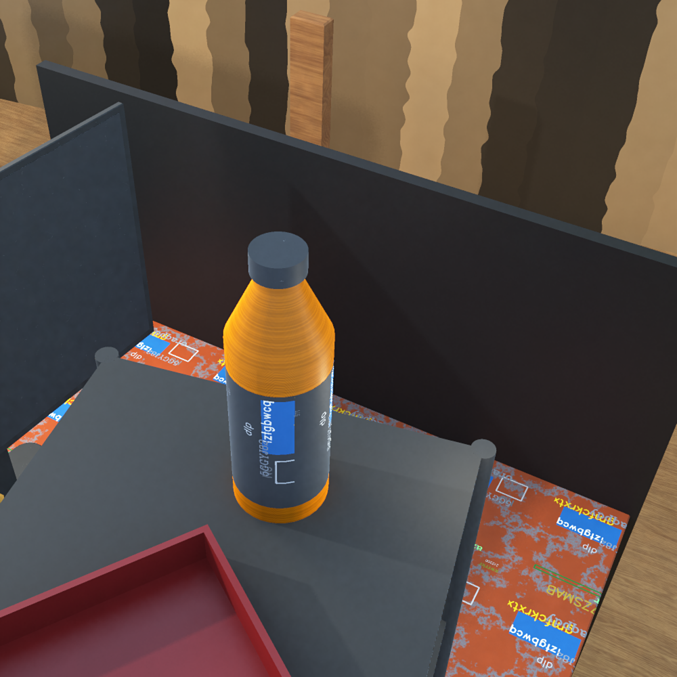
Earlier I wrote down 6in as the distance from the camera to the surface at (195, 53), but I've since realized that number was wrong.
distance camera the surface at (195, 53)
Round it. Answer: 133in
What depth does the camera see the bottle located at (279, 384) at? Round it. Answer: 19in
